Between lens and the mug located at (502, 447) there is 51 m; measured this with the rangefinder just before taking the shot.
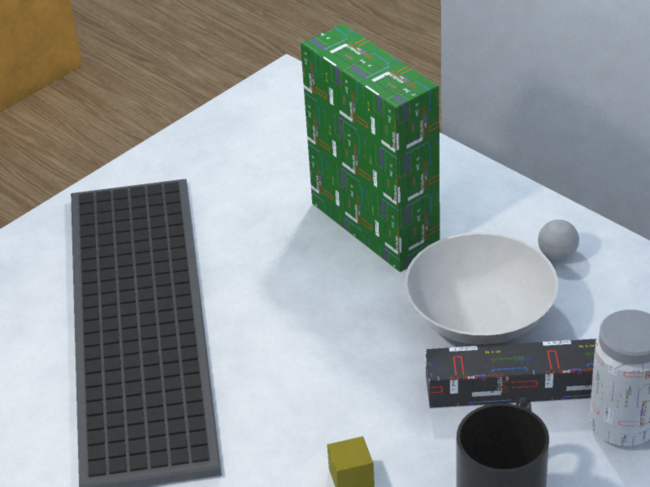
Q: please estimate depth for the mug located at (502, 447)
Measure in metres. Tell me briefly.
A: About 1.43 m, going by the photo. Is 51 m a typo?
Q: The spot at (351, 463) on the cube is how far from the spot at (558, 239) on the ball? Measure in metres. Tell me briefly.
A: About 0.37 m.
